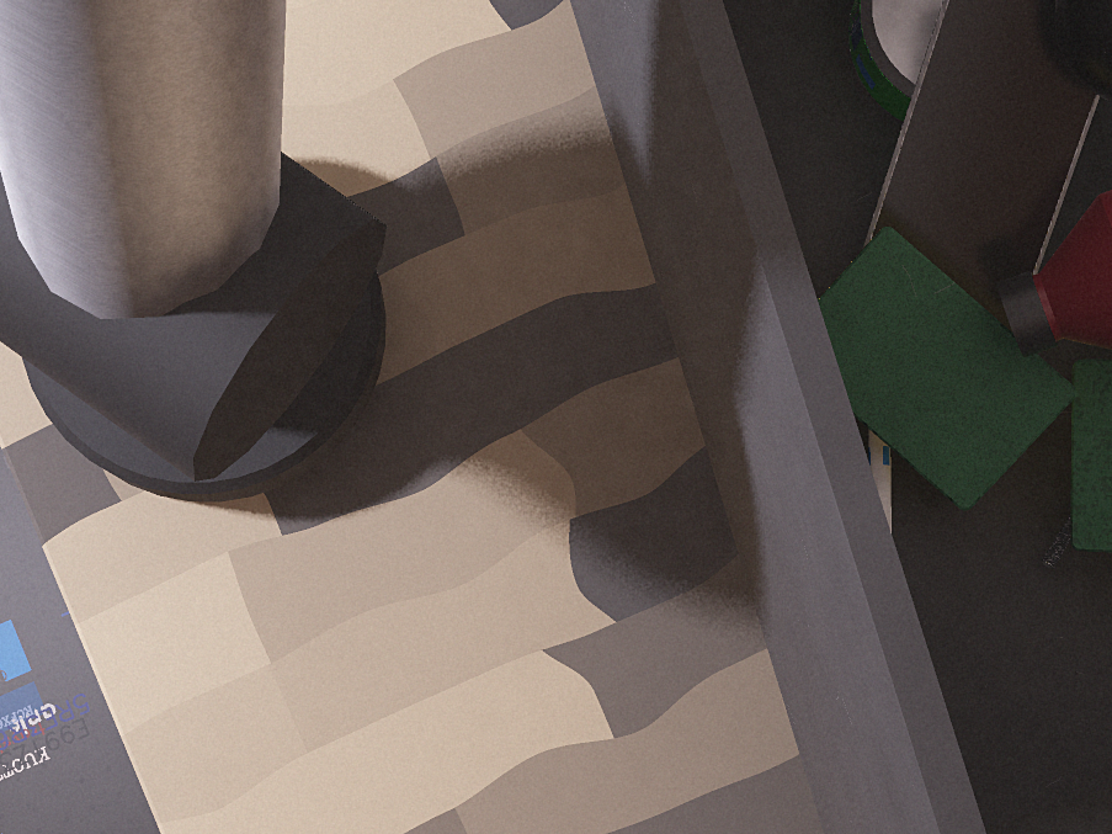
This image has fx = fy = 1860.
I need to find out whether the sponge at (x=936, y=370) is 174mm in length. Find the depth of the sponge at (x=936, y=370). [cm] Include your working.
Physical size ≈ 9.7 cm
Opposite edges: (832, 285), (1022, 452)
Apparent size = √((1022 − 832)² + (452 − 285)²) = 253 px
Depth = focal length × physical size ÷ apparent size = 1860 × 9.7 ÷ 253 = 71.3 cm
